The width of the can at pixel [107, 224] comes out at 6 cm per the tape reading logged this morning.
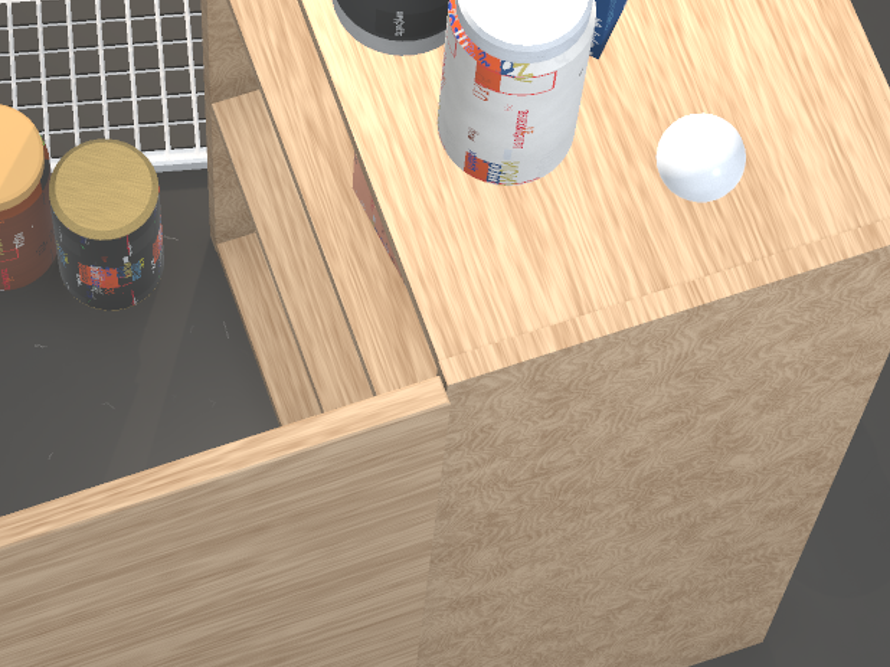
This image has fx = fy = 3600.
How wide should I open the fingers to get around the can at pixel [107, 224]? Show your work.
Physical size ~ 6.0 cm (from the question)
There's nothing to calculate: the width is 6.0 cm.
